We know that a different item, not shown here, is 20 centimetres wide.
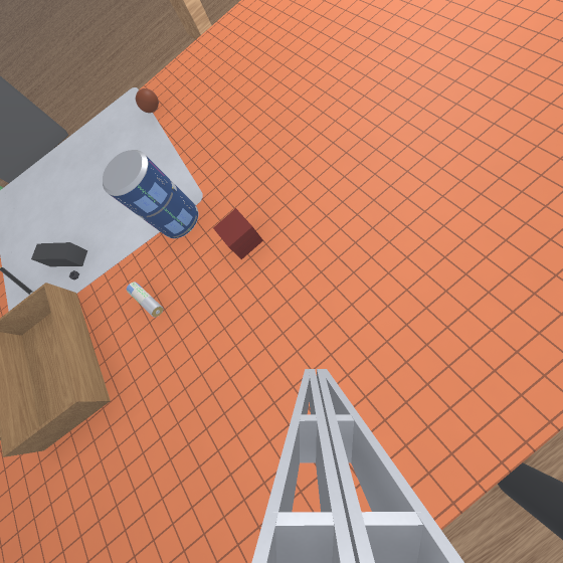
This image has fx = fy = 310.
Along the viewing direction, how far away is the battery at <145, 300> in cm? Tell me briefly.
Close to 43.7 centimeters.
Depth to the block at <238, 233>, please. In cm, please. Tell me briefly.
About 39.9 centimeters from the camera.
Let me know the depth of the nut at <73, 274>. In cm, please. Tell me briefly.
I'd estimate 51.8 centimeters.
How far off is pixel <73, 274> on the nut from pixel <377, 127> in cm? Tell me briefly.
Straight line: 52.4 centimeters.
